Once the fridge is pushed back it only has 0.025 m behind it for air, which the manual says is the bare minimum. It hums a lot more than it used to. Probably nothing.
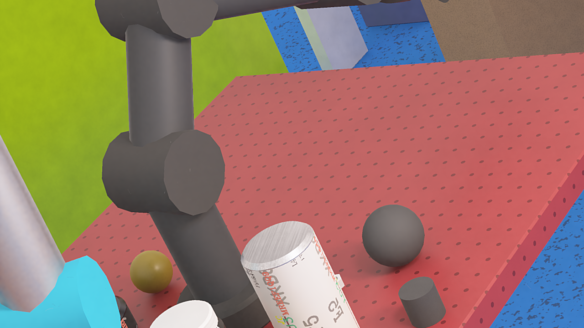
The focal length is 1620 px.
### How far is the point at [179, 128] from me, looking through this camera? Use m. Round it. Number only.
1.4

